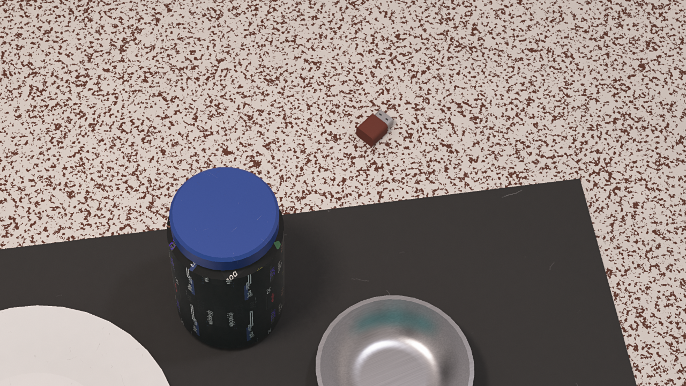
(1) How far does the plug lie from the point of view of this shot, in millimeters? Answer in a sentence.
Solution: The scene depth at the plug is 1146 mm.
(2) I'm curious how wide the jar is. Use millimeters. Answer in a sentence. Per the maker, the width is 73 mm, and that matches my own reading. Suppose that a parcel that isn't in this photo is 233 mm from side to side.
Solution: Measured across, the jar comes to 73 mm.
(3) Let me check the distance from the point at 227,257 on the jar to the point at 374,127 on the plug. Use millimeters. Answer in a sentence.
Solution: Measured in 3D, the distance from the point at 227,257 on the jar to the point at 374,127 on the plug is 232 mm.
